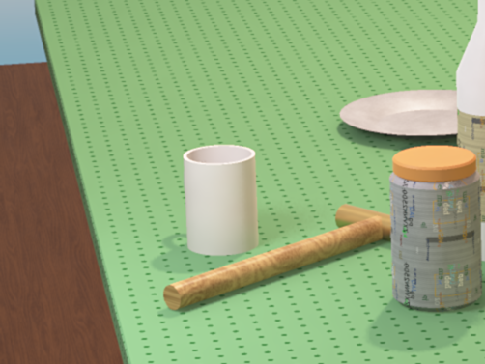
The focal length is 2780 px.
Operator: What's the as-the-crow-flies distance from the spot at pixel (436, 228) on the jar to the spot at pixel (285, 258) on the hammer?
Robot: 0.2 m
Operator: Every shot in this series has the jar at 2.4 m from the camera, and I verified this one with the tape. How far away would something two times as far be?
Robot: 4.8 m
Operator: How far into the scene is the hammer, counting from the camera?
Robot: 2.5 m
